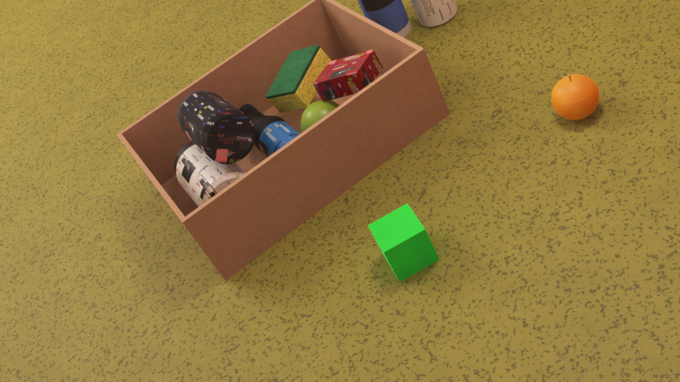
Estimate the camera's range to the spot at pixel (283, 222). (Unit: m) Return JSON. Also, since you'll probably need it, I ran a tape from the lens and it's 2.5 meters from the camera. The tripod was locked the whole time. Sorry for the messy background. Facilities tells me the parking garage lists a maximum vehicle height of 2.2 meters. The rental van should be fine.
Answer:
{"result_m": 2.5}
